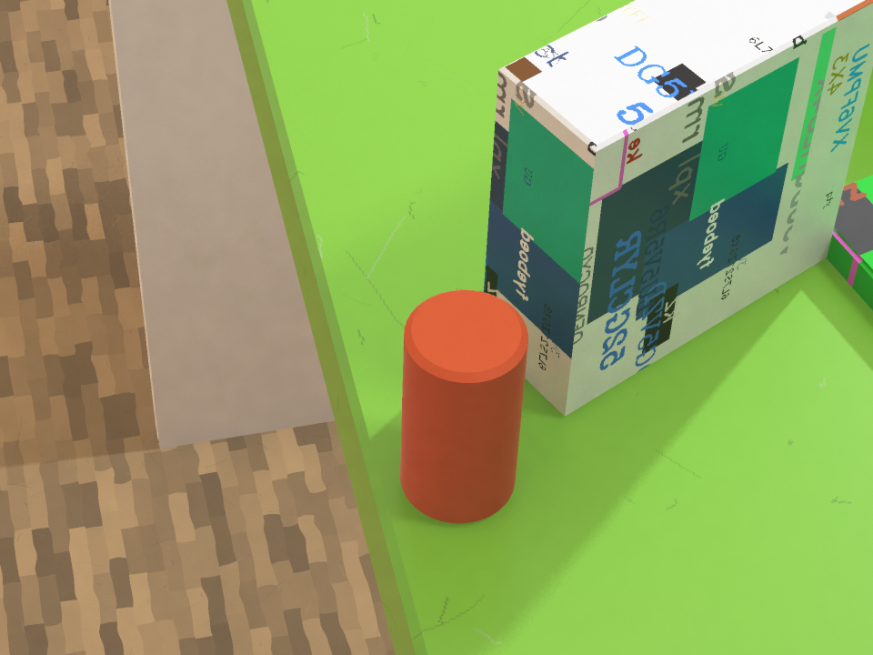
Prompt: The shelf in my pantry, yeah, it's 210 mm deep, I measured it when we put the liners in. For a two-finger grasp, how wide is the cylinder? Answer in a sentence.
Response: I'd estimate 24 mm.

